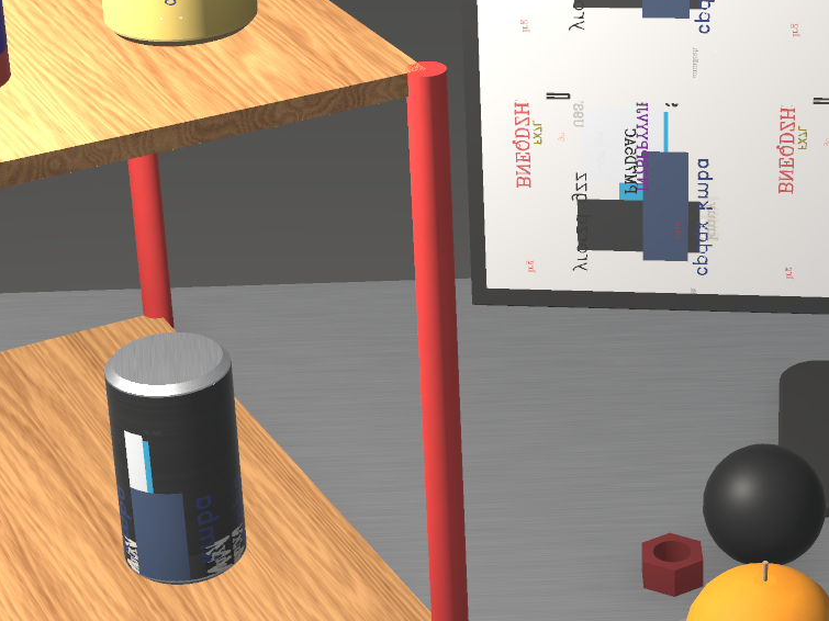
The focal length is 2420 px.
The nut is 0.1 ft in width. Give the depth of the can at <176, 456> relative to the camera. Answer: Measured from the camera, the can at <176, 456> is 3.8 ft away.
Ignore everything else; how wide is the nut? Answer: Measured across, the nut comes to 0.1 ft.
